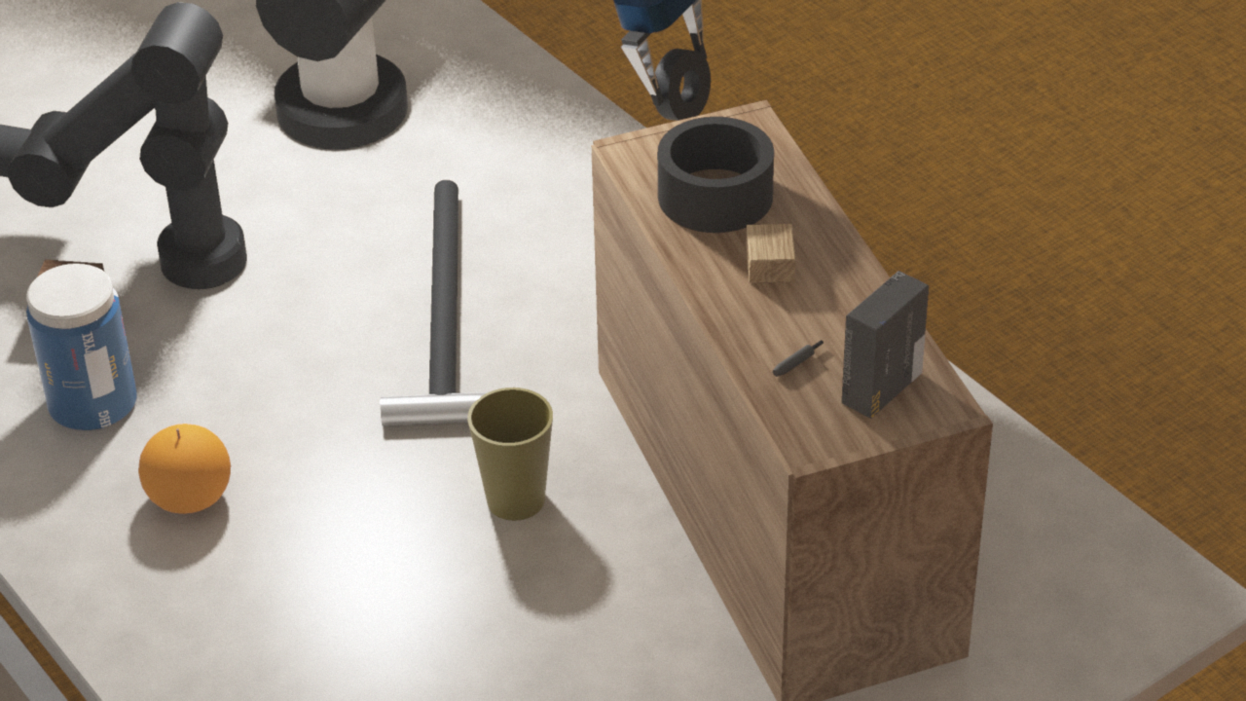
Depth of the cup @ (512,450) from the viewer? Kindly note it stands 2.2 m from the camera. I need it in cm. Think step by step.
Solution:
Depth: about 220.0 cm, as given
No estimate is needed, so the answer is 220.0 cm.
